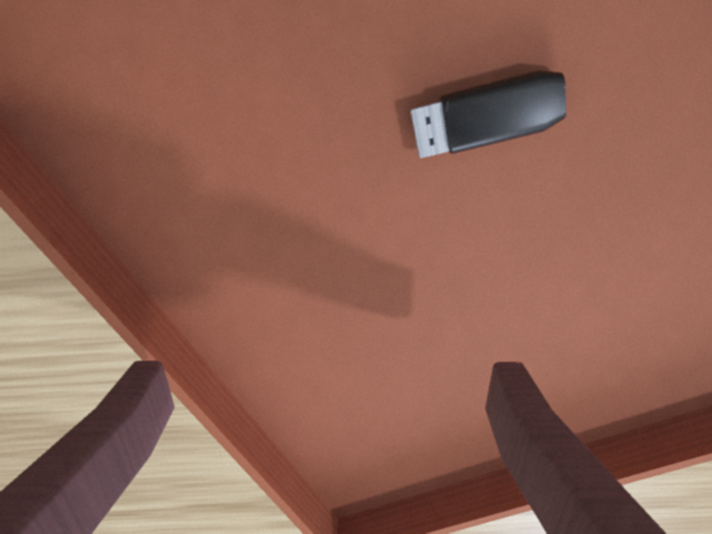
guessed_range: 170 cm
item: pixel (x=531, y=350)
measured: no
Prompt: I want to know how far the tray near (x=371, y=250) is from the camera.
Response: 15.2 cm

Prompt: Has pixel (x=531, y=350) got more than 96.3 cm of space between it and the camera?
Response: Nope

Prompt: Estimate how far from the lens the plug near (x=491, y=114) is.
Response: 12.3 cm

